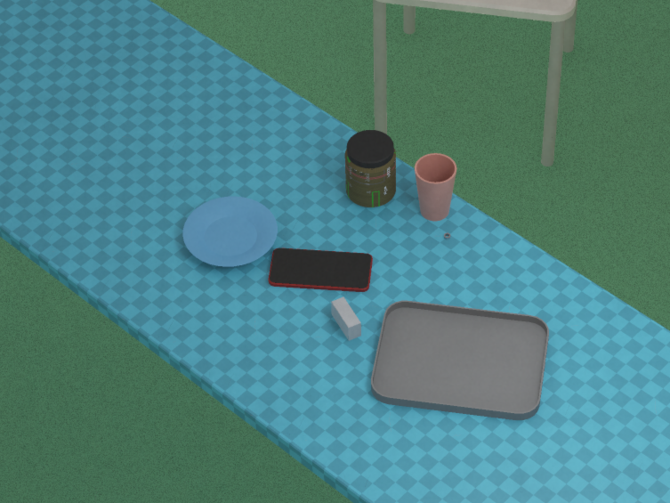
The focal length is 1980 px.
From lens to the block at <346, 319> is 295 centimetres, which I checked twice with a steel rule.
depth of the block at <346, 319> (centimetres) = 295
